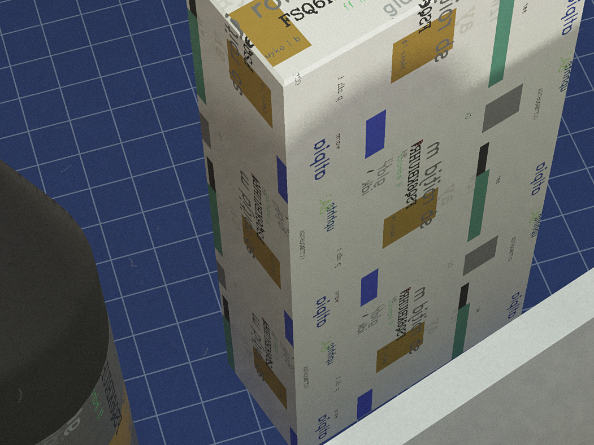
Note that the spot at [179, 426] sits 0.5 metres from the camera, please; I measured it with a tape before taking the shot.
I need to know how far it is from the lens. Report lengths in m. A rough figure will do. 0.5
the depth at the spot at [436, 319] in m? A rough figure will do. 0.48
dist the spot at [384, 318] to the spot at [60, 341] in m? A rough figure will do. 0.12
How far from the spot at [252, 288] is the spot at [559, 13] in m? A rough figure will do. 0.11
